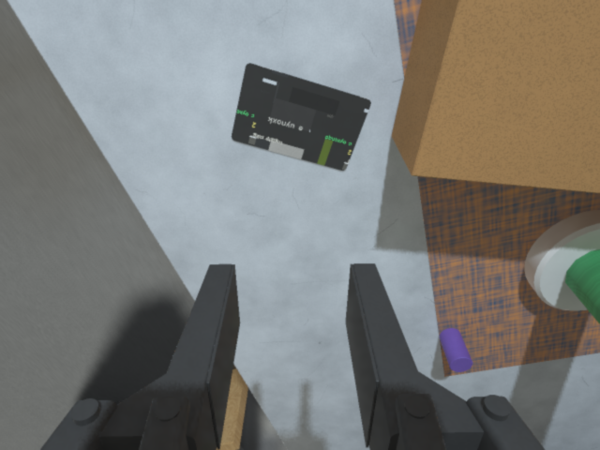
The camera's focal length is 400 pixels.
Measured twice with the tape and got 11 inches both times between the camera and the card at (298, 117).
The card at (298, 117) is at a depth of 11 inches.
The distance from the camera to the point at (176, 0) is 9.6 inches.
